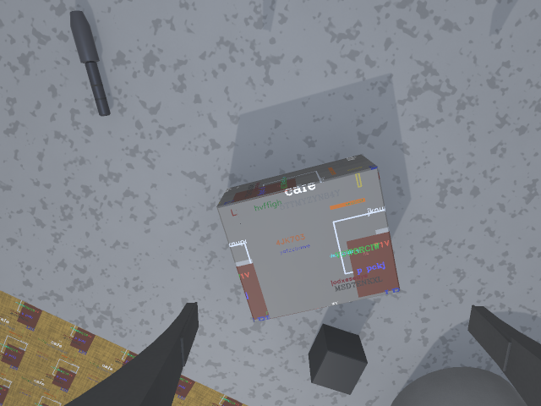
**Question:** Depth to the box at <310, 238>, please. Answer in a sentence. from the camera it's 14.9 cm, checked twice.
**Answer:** The depth is 14.9 cm.

